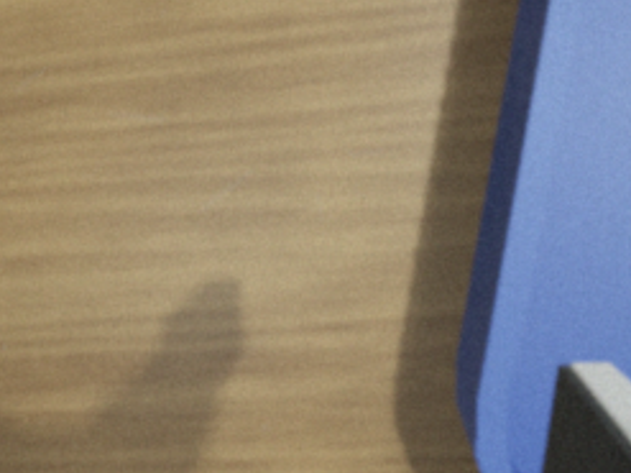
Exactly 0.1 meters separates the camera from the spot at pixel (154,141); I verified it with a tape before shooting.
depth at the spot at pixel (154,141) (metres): 0.1
